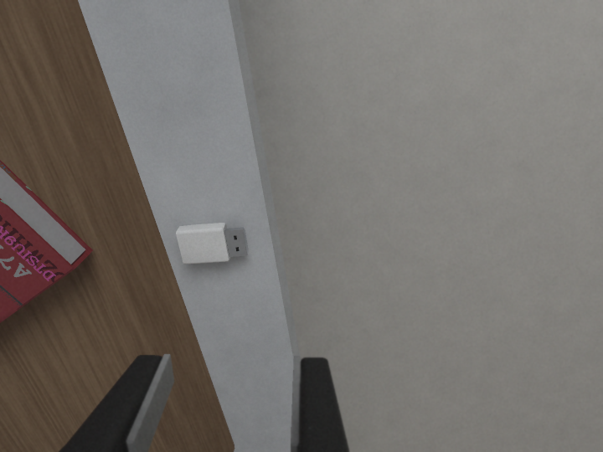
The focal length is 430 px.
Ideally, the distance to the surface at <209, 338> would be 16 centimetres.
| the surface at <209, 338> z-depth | 24 centimetres |
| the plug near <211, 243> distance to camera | 20 centimetres |
